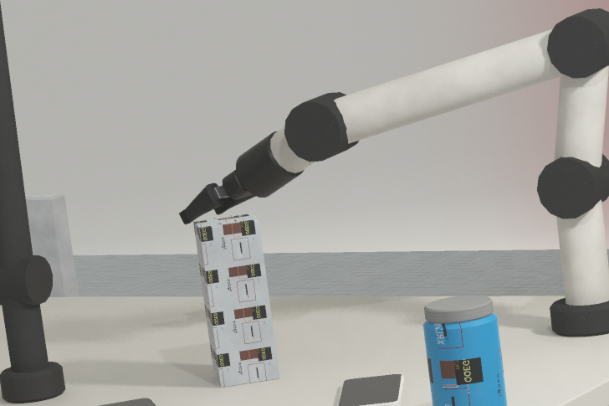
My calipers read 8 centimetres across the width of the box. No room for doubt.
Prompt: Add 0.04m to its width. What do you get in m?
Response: 0.12

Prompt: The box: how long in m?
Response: 0.21

